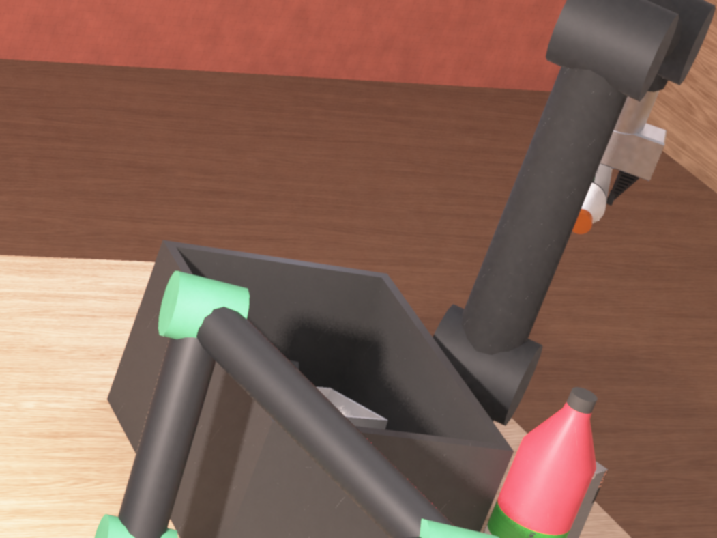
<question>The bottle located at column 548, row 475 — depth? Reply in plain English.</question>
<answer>Depth: 3.36m.</answer>
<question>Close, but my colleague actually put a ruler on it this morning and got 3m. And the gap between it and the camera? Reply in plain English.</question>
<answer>Depth: 3m.</answer>
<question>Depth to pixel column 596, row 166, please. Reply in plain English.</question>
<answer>It's 3.16m away.</answer>
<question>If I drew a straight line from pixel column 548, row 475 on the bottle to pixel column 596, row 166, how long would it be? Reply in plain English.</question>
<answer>0.35m</answer>
